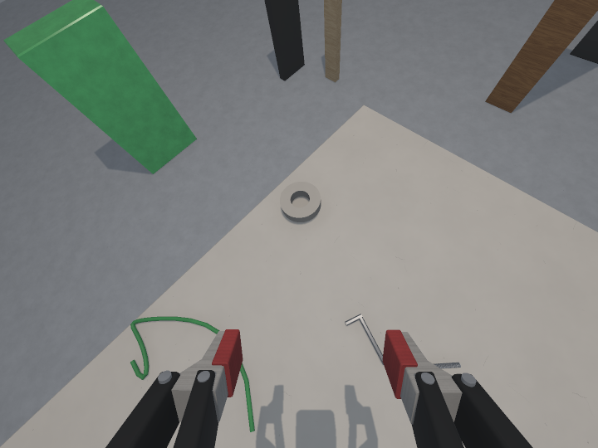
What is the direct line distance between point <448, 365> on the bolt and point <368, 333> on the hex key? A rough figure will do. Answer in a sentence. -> As the crow flies, point <448, 365> on the bolt to point <368, 333> on the hex key is 10 cm.
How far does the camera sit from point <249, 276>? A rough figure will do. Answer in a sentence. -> The depth of point <249, 276> is 38 cm.
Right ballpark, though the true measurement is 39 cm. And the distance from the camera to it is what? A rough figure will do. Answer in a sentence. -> The range from the camera to point <249, 276> is 39 cm.
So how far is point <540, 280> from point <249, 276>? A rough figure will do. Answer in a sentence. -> The vector from point <540, 280> to point <249, 276> has a length of 41 cm.
